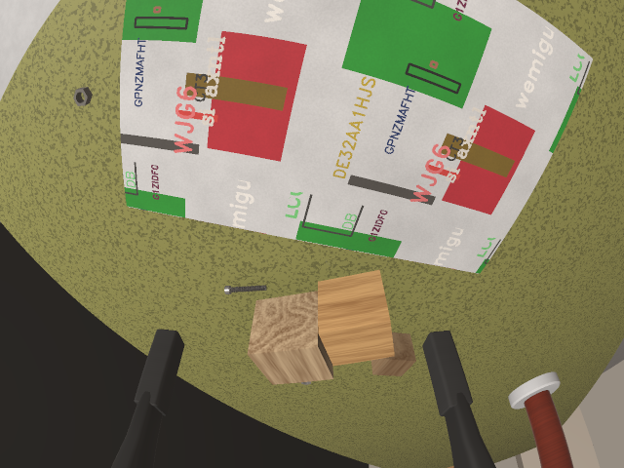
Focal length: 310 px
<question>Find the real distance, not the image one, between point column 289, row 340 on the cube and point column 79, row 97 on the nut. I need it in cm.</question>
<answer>approx. 19.1 cm</answer>
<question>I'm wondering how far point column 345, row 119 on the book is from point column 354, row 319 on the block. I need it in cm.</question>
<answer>approx. 11.3 cm</answer>
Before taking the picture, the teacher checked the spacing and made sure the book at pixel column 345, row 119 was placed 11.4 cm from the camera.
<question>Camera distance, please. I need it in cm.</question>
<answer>11.4 cm</answer>
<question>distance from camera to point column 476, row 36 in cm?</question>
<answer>approx. 9 cm</answer>
